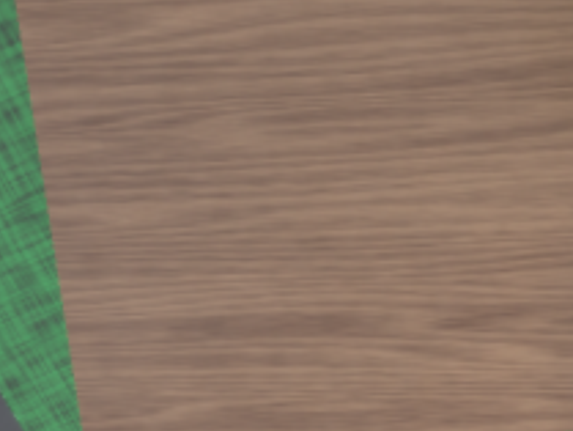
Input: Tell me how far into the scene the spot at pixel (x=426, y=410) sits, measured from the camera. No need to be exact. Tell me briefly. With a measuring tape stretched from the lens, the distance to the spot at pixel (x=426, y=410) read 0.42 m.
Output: The camera is 0.42 m from the spot at pixel (x=426, y=410).
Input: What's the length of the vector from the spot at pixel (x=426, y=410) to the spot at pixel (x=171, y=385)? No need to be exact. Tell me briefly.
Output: Straight line: 0.11 m.
